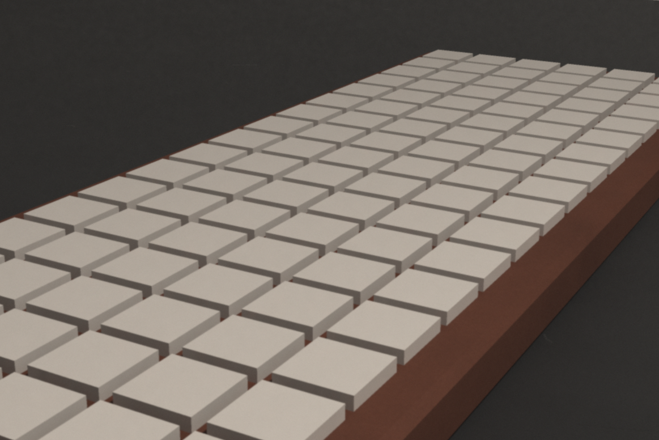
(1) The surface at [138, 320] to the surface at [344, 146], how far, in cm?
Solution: I get 12.7 cm.
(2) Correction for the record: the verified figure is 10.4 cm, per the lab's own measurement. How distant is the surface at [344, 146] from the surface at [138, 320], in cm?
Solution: Straight line: 10.4 cm.
